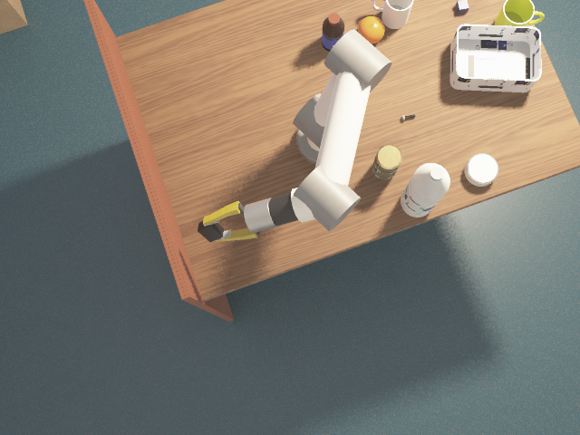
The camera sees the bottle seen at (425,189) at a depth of 1.74 m.
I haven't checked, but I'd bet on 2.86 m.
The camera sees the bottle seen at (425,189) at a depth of 1.74 m.
